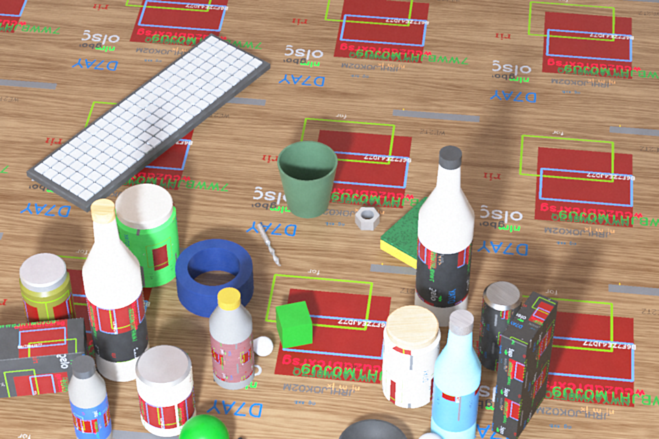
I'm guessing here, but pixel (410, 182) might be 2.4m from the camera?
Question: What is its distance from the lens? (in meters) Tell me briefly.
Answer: Approximately 2.65m.

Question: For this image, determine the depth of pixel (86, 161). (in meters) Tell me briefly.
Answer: Approximately 2.66m.

